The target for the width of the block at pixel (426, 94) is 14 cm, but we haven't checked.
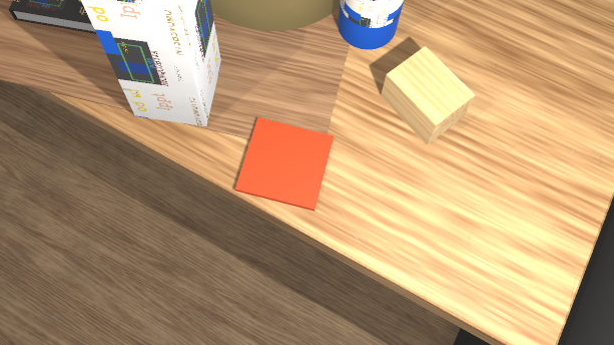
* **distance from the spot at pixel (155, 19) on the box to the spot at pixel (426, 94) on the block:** 25.8 cm.
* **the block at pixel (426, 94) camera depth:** 62 cm.
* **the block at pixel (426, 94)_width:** 7.3 cm.
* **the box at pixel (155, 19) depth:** 49.3 cm.
